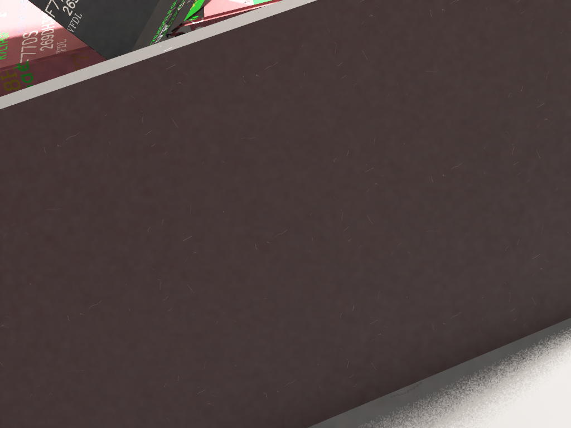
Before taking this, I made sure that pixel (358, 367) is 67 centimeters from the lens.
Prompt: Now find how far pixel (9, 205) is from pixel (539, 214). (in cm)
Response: Going straight from pixel (539, 214) to pixel (9, 205) covers 17.5 centimeters.

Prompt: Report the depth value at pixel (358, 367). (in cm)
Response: The distance from the camera to pixel (358, 367) is 67 centimeters.

